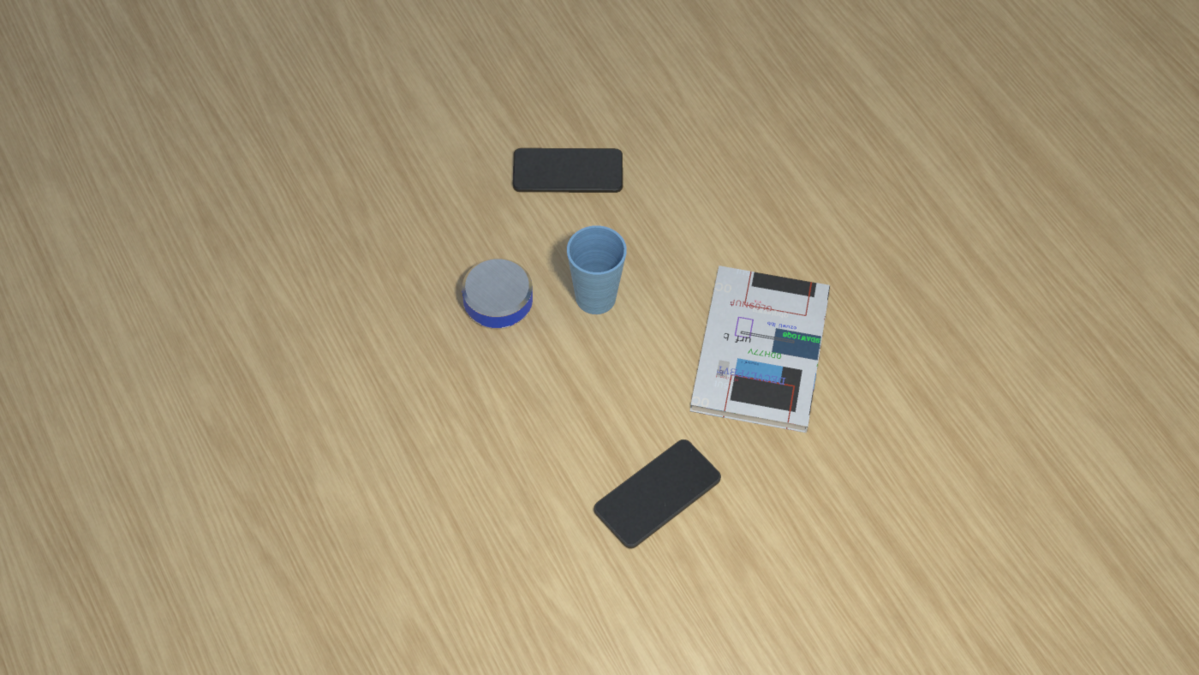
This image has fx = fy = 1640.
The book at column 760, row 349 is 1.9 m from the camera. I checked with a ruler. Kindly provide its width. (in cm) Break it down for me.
Depth ≈ 190.0 cm (from the question)
Edge pixels: (704, 338), (818, 359)
Size in the image = √((818 − 704)² + (359 − 338)²) = 116 px
Real size = depth × size in the image / focal length = 190.0 × 116 / 1640 = 13.4 cm
